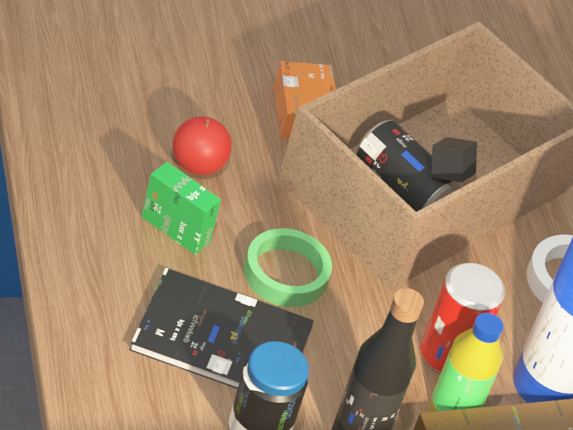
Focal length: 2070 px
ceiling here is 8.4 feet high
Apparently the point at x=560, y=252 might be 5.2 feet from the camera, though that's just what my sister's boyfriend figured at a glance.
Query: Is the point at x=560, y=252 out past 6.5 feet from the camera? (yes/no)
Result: yes
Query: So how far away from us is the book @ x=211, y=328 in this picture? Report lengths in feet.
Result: 7.4
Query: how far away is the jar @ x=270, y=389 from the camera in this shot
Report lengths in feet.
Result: 6.8
